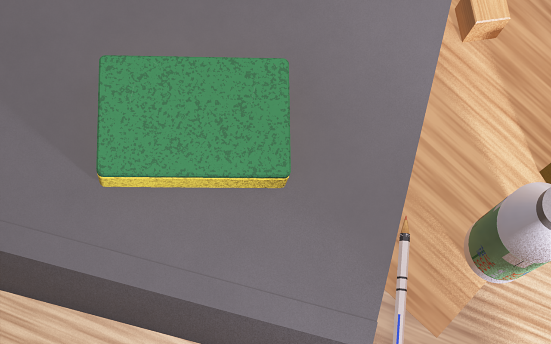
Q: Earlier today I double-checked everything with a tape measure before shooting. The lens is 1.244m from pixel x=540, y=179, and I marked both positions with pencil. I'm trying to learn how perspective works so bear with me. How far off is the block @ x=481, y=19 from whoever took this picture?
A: 1.217m.
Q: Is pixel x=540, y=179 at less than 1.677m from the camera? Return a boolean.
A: True
